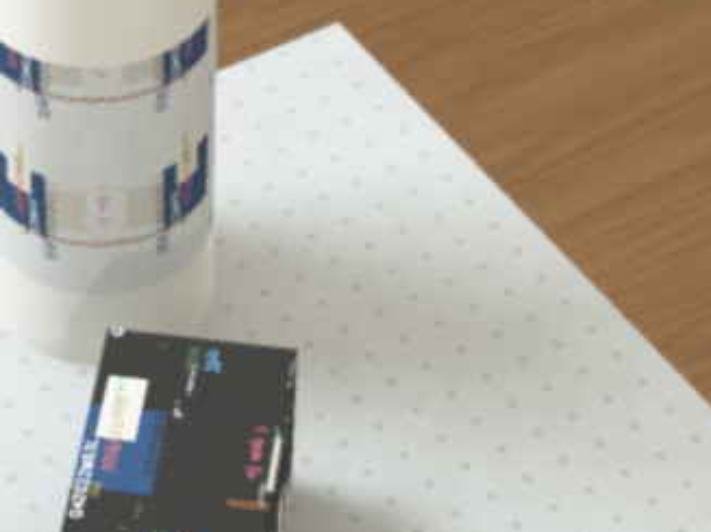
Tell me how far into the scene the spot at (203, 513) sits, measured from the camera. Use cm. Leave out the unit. 99.3
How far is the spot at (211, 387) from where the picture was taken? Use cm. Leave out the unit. 103.3
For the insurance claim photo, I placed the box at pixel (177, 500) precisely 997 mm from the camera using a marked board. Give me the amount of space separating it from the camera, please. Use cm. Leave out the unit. 99.7
